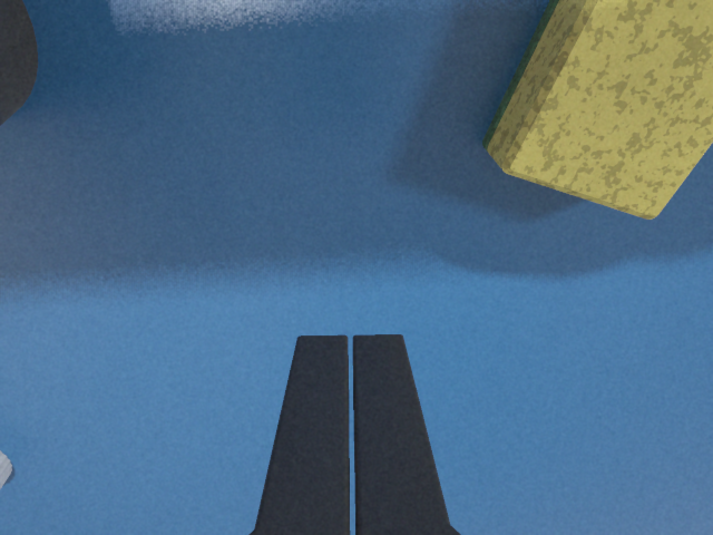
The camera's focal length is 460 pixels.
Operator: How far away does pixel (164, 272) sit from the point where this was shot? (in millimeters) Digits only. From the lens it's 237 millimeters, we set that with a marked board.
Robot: 237
